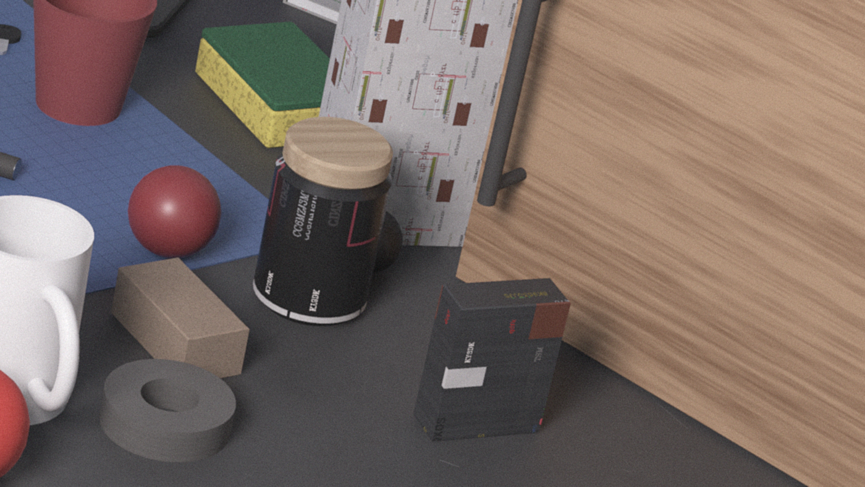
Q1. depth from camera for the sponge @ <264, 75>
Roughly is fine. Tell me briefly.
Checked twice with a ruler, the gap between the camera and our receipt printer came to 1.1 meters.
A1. Looks like 2 meters.

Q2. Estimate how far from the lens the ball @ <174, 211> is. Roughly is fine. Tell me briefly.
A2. Looks like 1.8 meters.

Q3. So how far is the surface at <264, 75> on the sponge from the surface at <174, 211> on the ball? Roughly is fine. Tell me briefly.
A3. My estimate is 0.2 meters.

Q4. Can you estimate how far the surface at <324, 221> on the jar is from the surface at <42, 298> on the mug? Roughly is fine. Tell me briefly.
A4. It comes to 0.2 meters.

